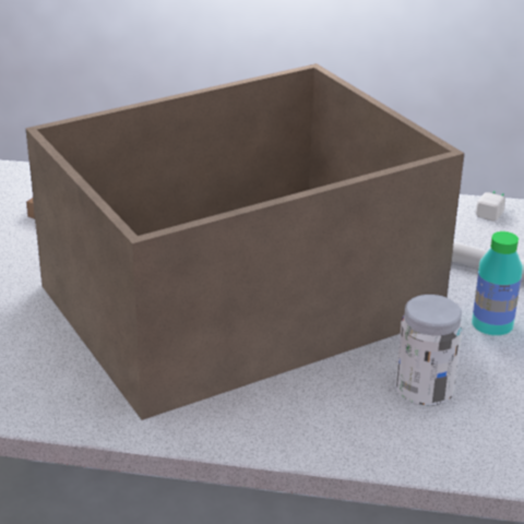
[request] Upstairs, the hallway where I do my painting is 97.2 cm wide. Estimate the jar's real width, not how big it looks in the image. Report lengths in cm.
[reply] 6 cm
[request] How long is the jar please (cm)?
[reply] 11.9 cm
